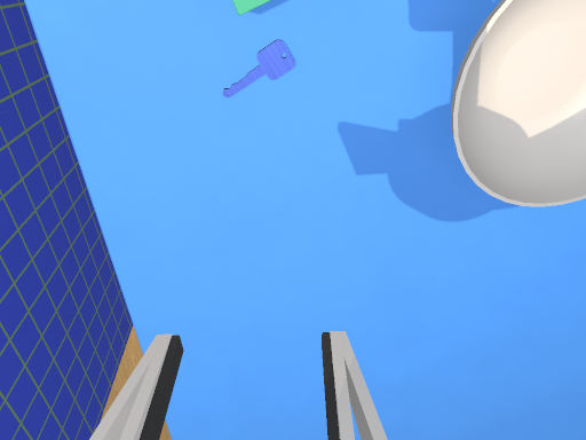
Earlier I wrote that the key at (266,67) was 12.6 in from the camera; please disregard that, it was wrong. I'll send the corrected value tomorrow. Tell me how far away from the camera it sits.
approximately 10.9 in
